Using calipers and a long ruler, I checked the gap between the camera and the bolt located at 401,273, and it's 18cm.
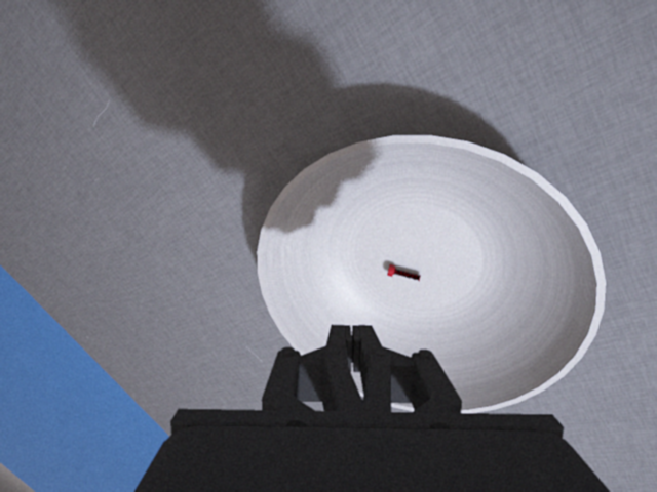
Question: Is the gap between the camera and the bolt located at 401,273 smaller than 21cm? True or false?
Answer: true

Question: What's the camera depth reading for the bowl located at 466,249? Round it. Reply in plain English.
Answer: That's 17cm.

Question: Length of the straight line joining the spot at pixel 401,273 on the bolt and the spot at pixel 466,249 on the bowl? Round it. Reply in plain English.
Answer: It comes to 3cm.

